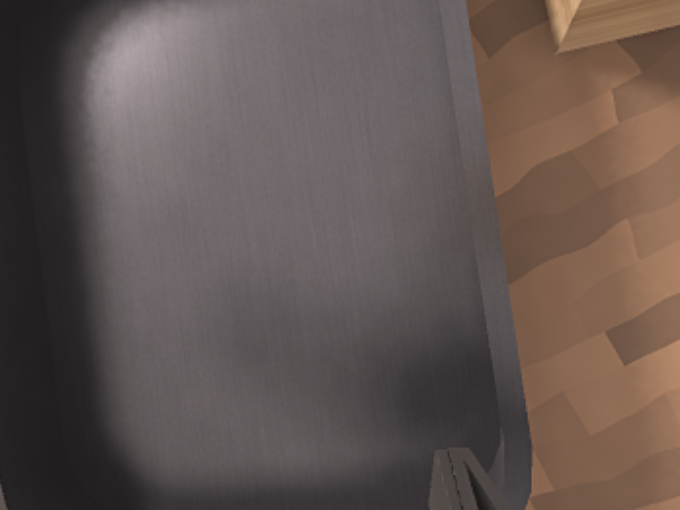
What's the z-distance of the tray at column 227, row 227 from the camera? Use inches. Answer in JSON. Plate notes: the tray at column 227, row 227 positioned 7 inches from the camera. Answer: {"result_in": 7}
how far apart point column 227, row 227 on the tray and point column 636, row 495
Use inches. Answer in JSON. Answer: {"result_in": 4.3}
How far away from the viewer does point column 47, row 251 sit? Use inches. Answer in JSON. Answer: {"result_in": 7.4}
